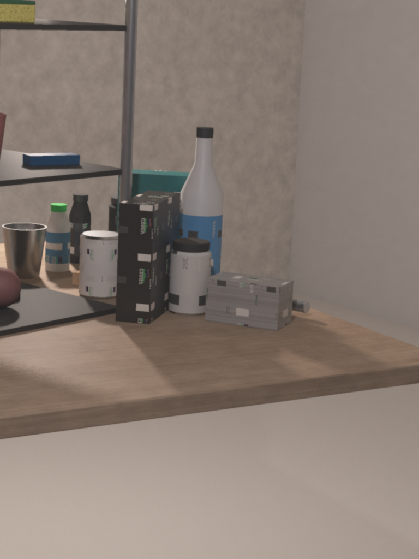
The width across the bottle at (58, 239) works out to 0.05 m.
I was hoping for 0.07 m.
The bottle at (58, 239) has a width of 0.05 m.
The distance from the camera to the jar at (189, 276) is 2.36 m.
